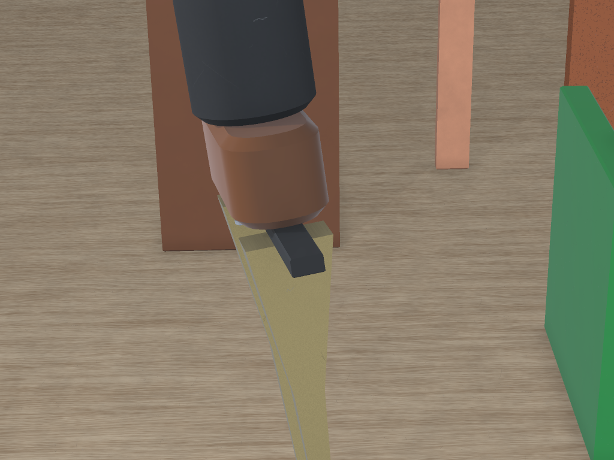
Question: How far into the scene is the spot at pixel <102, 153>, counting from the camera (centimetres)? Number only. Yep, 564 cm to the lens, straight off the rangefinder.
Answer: 564

